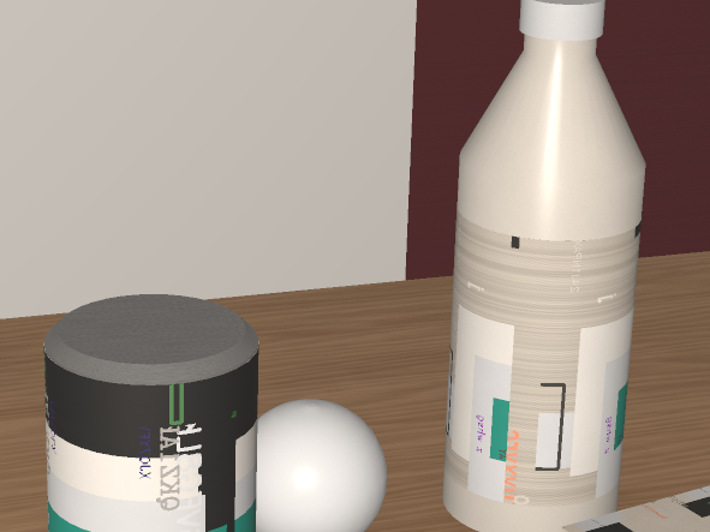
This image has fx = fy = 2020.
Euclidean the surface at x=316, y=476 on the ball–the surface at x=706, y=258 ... 41 centimeters
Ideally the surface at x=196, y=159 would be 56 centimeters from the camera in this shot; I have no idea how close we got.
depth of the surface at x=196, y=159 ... 160 centimeters
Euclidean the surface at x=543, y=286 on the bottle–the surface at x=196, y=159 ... 90 centimeters
